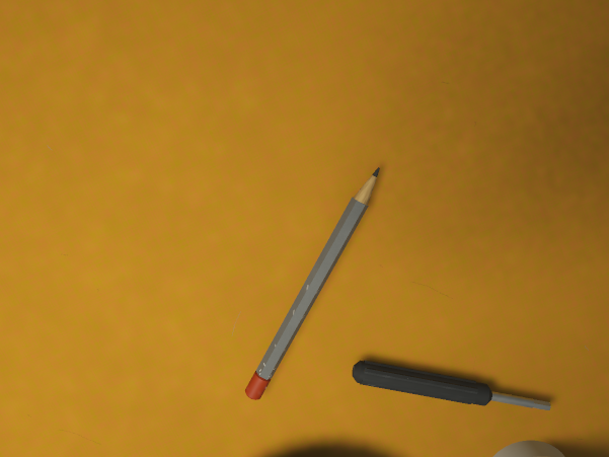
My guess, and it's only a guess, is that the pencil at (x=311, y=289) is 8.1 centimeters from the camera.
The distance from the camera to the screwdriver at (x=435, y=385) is 29.1 centimeters.
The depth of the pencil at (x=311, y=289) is 28.3 centimeters.
